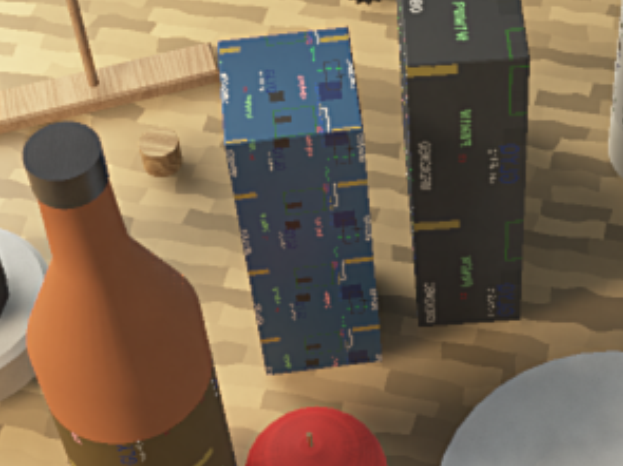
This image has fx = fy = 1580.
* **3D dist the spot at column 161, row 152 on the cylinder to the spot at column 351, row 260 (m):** 0.206
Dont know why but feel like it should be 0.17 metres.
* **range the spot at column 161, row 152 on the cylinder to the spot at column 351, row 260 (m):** 0.206
